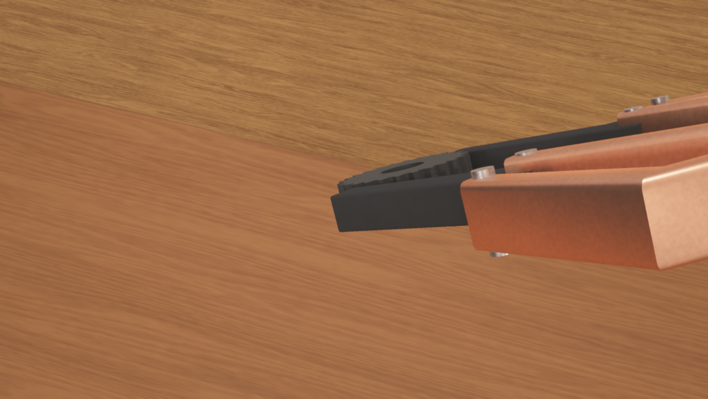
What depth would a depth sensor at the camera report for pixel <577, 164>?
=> approximately 14.2 centimetres
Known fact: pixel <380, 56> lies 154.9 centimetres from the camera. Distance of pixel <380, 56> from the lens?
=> 154.9 centimetres
